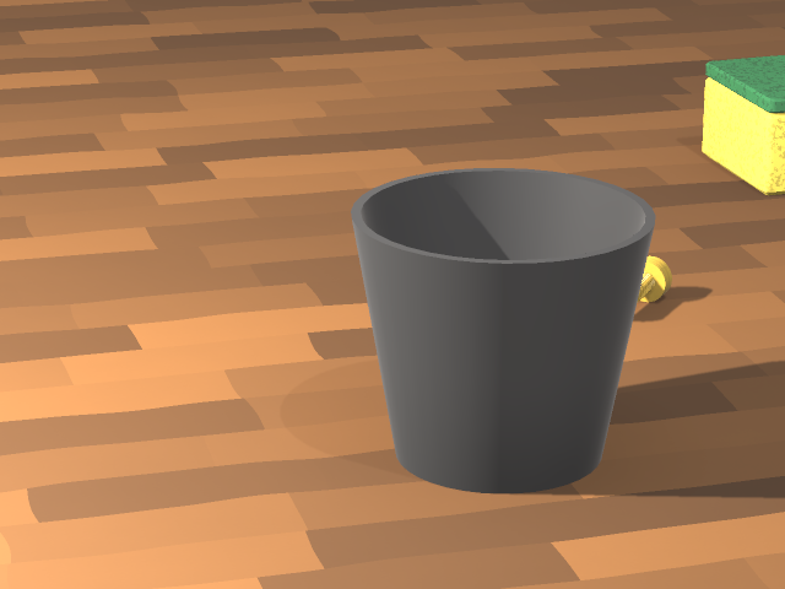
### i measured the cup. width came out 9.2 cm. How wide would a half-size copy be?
4.6 cm

